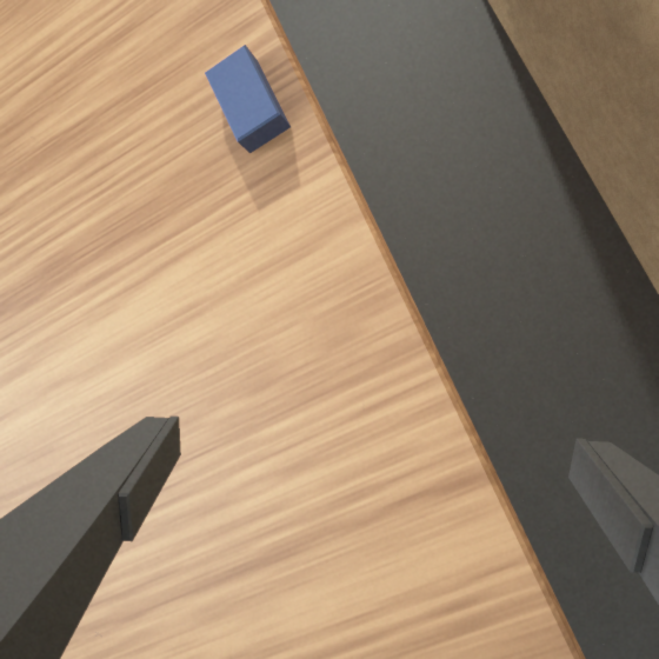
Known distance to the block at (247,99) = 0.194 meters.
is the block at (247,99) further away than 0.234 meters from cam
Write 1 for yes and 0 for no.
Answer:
0
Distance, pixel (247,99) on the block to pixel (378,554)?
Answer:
Between pixel (247,99) on the block and pixel (378,554), the distance is 0.16 meters.
